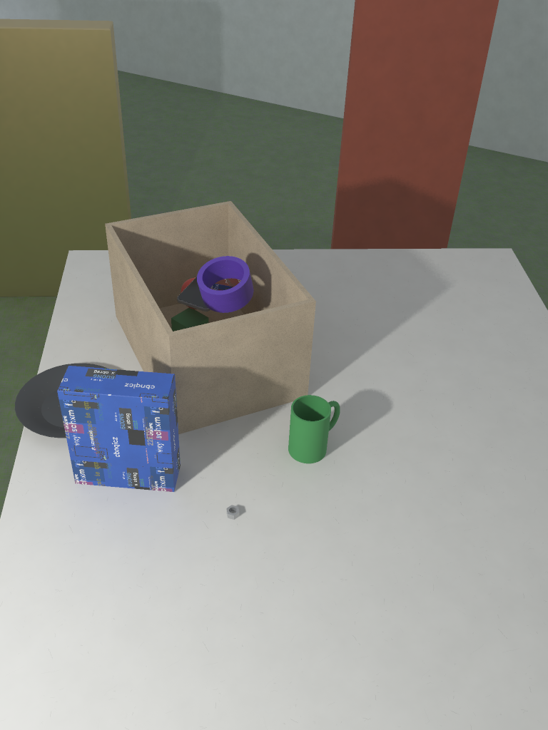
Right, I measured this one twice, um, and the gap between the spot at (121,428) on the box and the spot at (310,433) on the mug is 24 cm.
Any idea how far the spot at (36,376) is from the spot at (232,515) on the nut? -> 37.7 cm
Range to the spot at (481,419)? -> 109.5 cm
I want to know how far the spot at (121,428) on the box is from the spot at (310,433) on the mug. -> 24 cm
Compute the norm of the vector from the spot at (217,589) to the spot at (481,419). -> 46.3 cm
